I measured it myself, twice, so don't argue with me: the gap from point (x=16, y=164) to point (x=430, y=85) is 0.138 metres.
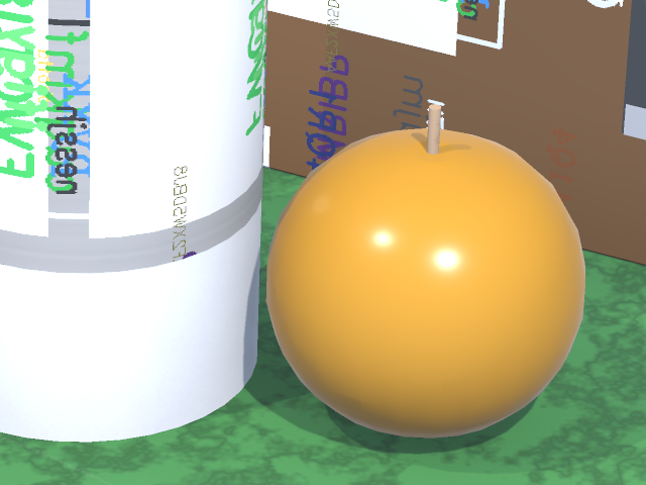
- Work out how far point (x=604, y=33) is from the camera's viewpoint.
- 0.877 metres
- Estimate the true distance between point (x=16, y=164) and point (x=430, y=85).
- 0.138 metres
